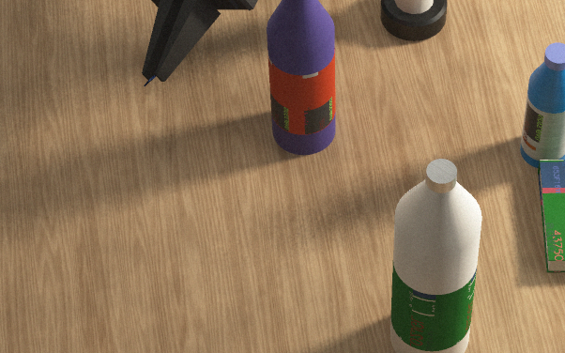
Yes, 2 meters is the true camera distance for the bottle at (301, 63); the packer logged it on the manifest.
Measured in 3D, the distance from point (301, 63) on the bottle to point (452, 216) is 0.33 meters.
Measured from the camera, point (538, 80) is 2.01 meters away.
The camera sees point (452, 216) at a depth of 1.76 meters.
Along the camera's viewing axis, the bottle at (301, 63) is 2 meters out.
